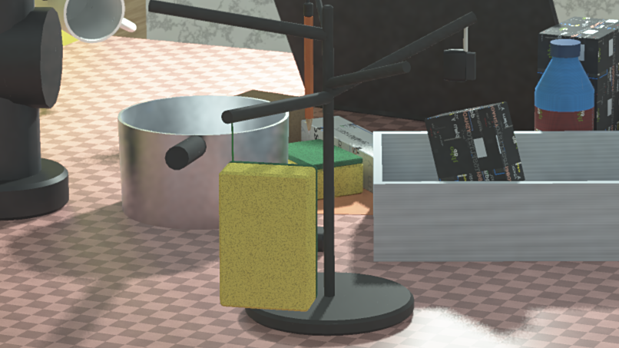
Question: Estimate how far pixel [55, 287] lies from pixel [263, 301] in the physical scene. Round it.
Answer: 33 centimeters

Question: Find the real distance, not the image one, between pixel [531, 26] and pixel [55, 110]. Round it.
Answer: 59 centimeters

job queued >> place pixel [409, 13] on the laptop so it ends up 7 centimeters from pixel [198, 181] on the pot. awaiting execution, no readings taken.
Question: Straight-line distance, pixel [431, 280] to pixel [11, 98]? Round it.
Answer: 48 centimeters

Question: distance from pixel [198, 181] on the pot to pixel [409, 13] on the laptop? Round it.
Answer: 43 centimeters

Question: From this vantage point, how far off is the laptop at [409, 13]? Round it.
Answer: 304 centimeters

